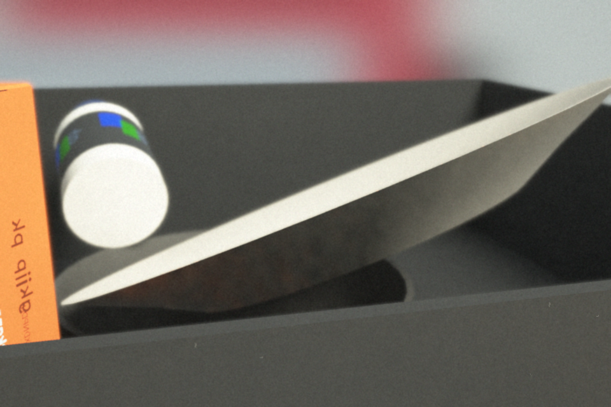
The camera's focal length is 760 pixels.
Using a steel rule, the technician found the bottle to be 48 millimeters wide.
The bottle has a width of 48 millimeters.
